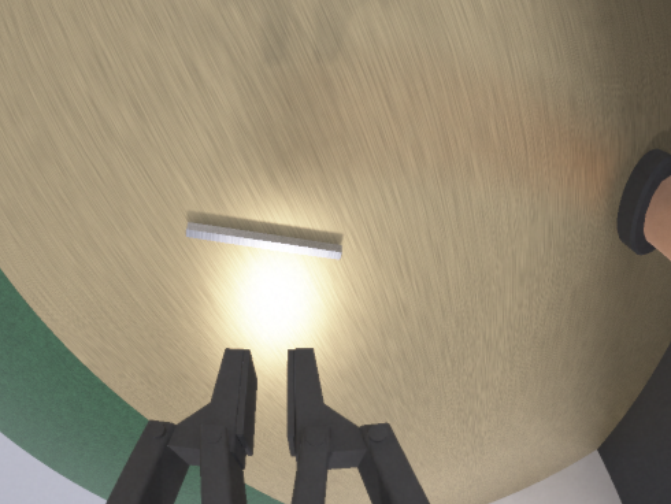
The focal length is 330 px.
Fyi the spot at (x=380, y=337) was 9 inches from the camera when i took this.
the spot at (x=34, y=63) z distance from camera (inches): 4
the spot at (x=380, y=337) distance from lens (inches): 9
